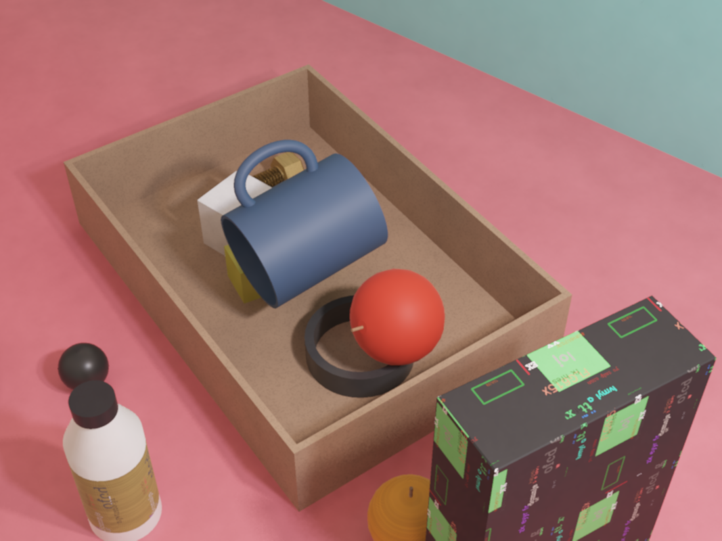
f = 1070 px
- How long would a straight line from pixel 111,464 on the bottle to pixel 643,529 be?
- Approx. 37 cm
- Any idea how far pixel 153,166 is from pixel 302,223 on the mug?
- Approx. 24 cm
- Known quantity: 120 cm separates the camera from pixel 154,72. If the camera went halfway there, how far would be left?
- 60 cm
